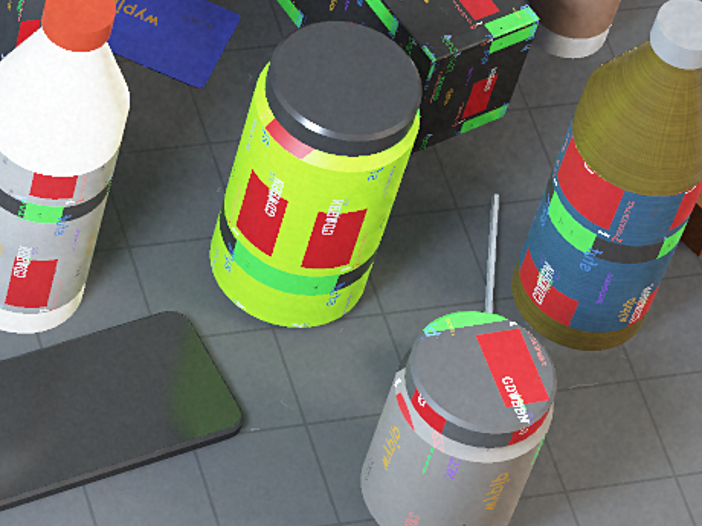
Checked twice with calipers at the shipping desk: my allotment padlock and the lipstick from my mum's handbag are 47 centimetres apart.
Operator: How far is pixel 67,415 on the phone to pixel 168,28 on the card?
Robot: 25 centimetres or so.
